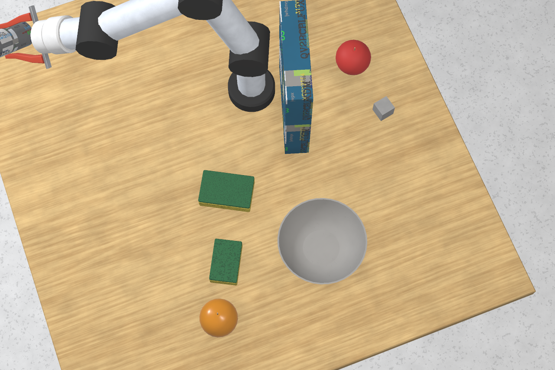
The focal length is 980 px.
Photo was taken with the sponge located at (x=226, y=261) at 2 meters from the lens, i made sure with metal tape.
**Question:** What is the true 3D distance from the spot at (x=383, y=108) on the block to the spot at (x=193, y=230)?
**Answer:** I get 0.48 meters.

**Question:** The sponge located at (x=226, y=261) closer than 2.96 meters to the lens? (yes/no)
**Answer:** yes

